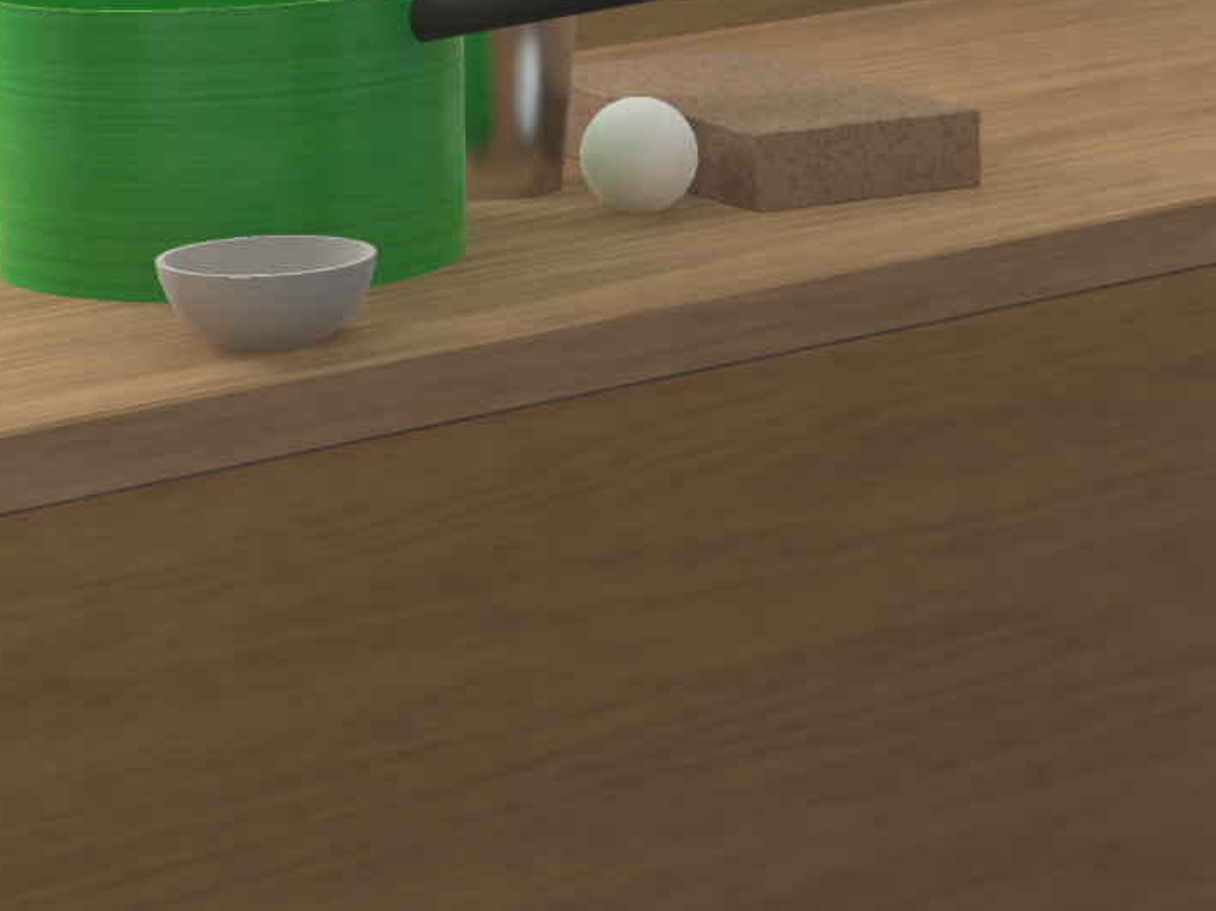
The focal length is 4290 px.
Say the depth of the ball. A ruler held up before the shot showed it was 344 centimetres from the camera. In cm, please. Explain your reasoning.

Depth: about 344.0 cm (from the question)
No estimate is needed, so the answer is 344.0 cm.
